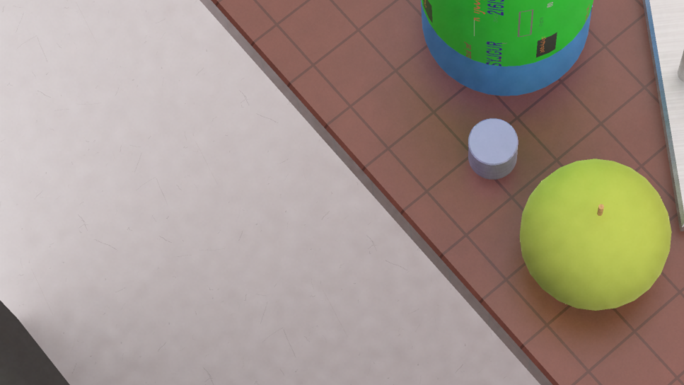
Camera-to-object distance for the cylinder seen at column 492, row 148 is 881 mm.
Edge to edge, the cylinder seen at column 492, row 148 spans 24 mm.
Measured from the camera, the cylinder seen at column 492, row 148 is 881 mm away.
